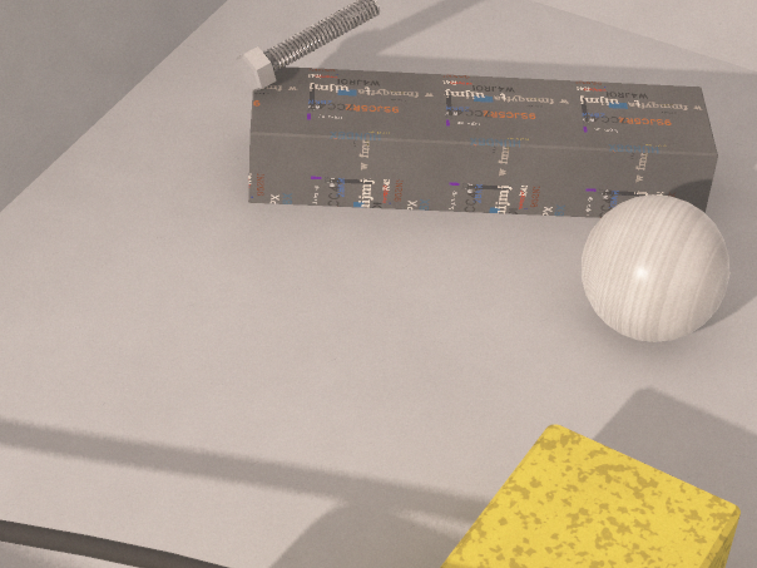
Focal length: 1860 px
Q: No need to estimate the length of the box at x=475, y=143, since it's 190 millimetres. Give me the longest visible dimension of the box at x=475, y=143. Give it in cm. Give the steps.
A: Physical size ≈ 19.0 cm, as given
There's nothing to calculate: the length is 19.0 cm.
